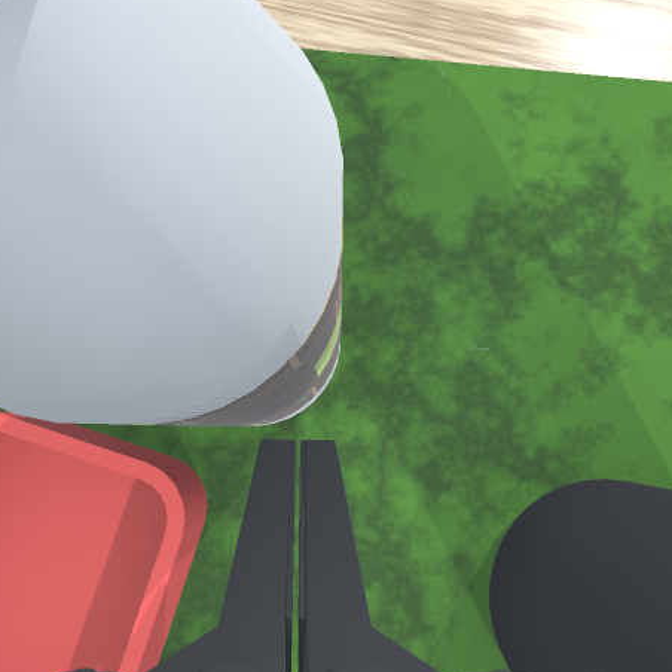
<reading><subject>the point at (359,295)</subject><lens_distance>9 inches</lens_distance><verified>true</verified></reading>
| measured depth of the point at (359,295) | 9 inches |
